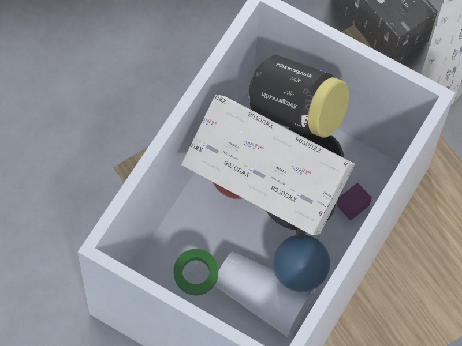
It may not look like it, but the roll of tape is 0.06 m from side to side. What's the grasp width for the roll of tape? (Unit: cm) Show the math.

Actual size ≈ 6.0 cm (from the question)
So the width is 6.0 cm.
